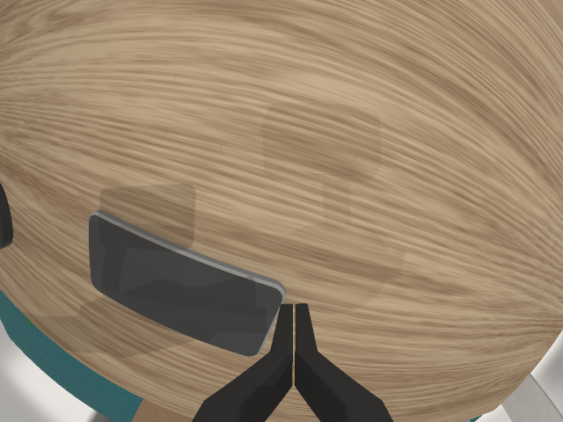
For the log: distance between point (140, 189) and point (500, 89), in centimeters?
27.2 centimetres

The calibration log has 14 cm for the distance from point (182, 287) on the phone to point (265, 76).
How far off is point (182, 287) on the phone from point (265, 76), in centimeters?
14 centimetres

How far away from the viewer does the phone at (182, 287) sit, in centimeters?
14.3 centimetres

